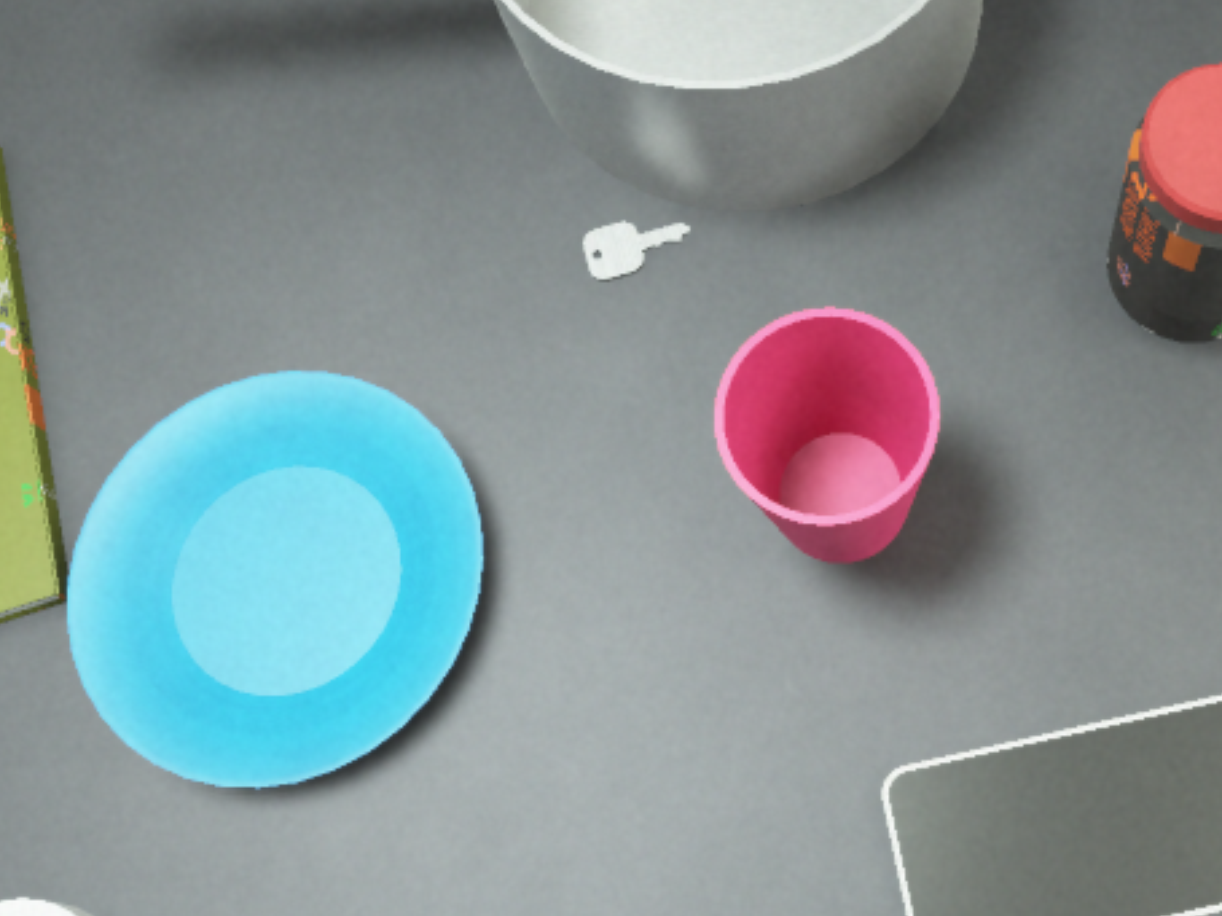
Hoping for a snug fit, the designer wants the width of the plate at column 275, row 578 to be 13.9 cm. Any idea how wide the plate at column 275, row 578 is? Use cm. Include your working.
Depth ≈ 70.0 cm
Endpoints: (128, 743), (420, 414)
Size in pixels = √((420 − 128)² + (743 − 414)²) = 440 px
Focal length ≈ 1920 px
True size = depth × size in pixels ÷ focal length = 70.0 × 440 ÷ 1920 = 16.0 cm
